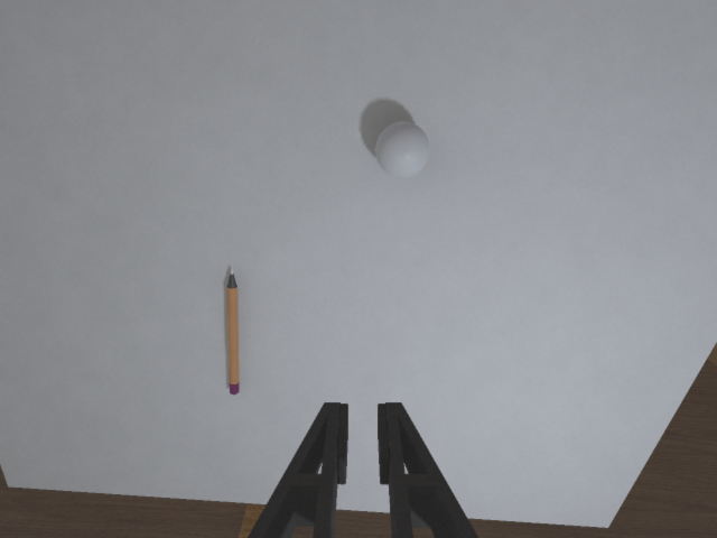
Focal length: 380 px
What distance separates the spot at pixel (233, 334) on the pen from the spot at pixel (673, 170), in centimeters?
43.2 cm
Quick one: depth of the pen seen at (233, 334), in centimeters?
38.5 cm
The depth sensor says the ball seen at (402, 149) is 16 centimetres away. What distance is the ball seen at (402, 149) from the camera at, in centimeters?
16 cm
